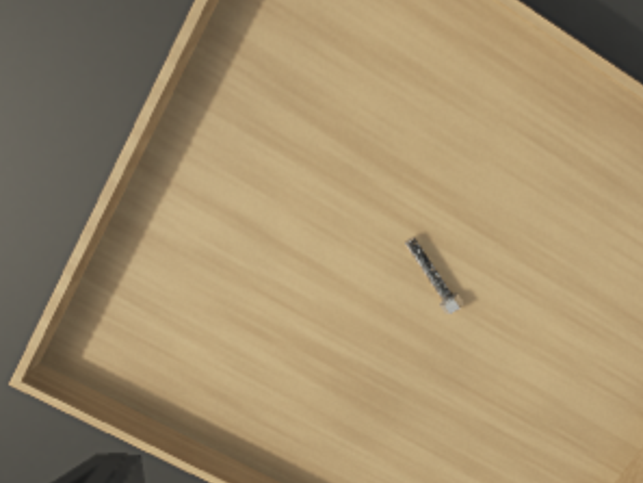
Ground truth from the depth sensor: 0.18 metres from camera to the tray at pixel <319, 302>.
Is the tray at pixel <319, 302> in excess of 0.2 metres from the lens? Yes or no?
no
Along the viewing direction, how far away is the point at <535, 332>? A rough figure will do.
~0.18 metres
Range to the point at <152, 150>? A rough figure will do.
~0.17 metres
